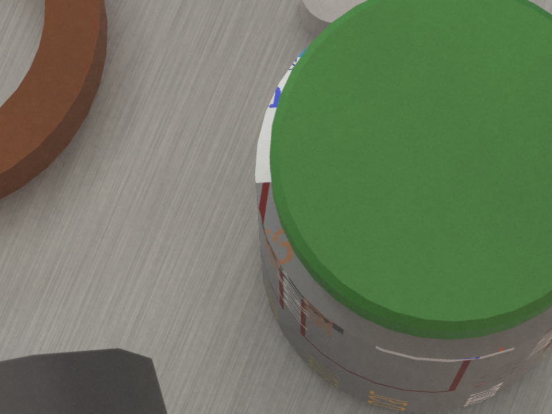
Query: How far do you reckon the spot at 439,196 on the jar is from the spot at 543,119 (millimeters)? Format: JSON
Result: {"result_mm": 29}
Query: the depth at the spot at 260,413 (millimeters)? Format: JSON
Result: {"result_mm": 607}
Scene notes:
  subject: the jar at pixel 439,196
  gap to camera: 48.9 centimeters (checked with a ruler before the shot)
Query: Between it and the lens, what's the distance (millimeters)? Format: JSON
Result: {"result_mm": 489}
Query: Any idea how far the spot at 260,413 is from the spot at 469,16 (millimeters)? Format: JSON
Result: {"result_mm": 151}
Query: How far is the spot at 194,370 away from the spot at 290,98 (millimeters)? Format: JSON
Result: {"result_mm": 133}
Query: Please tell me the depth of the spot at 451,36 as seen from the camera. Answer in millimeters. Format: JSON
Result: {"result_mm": 497}
